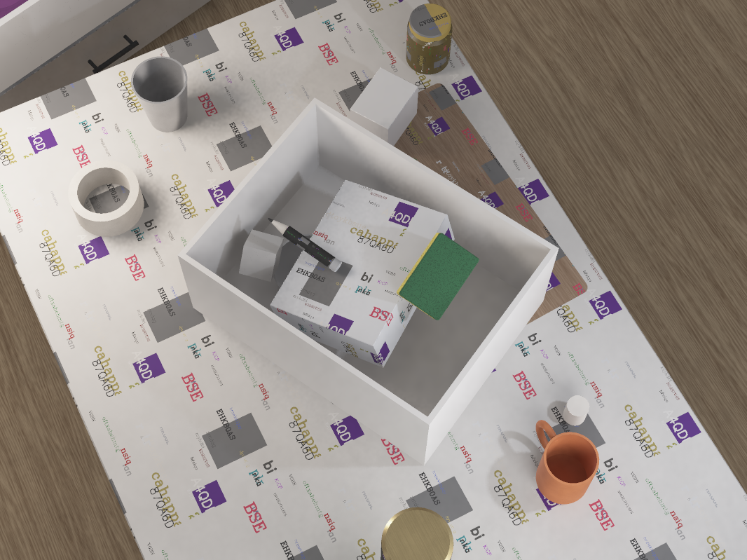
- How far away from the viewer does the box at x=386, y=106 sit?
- Roughly 1.93 m from the viewpoint.
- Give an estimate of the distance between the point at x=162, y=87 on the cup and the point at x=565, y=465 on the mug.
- Roughly 0.82 m in a straight line.
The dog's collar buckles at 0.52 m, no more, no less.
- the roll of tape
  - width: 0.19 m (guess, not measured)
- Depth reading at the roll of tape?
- 1.94 m from the camera.
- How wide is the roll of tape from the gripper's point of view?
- 0.1 m wide.
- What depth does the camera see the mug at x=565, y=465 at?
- That's 1.78 m.
